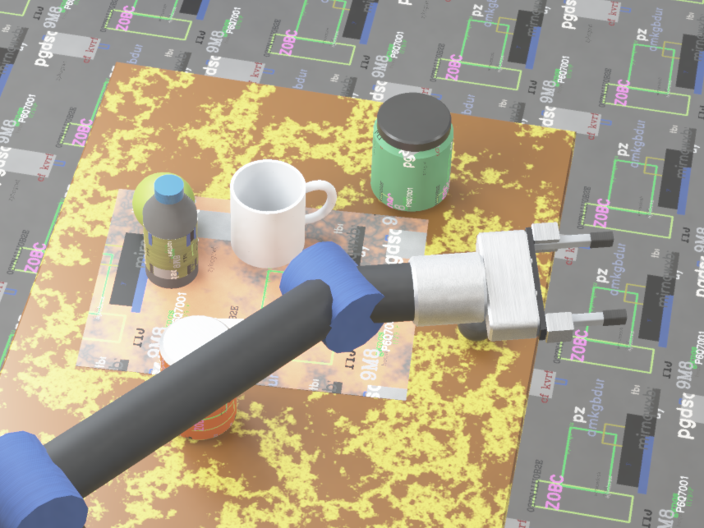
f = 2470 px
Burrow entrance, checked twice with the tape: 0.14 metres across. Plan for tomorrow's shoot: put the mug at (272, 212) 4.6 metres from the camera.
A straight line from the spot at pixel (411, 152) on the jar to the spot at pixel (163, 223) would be 0.28 metres long.
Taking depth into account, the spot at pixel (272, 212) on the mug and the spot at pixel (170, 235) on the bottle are 0.11 metres apart.
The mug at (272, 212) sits 2.53 metres from the camera.
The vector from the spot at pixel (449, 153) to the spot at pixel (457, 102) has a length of 1.43 metres.
